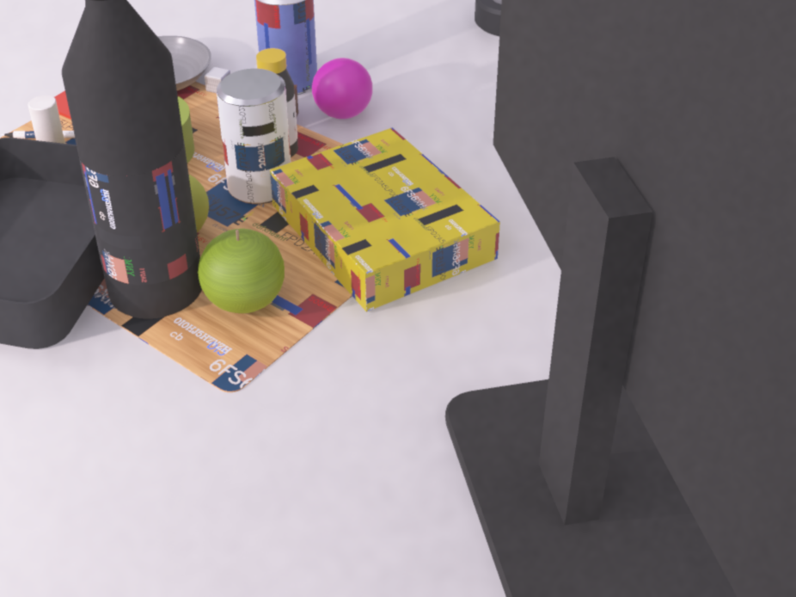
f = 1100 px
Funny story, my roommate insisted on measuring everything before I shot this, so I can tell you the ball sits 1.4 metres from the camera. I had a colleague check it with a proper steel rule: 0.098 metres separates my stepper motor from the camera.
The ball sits 1.4 metres from the camera.
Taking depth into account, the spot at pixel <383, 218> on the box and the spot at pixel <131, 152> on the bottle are 0.3 metres apart.
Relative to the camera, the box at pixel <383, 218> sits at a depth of 1.19 metres.
